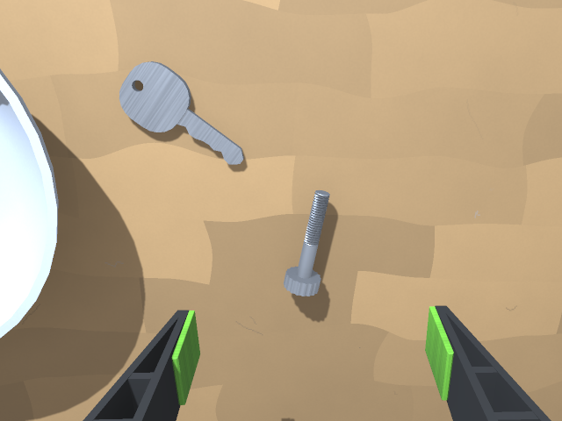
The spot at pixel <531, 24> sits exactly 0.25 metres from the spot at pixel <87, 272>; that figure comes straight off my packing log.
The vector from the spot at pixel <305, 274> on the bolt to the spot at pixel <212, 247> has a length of 0.05 metres.
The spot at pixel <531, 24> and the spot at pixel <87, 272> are 0.25 metres apart.
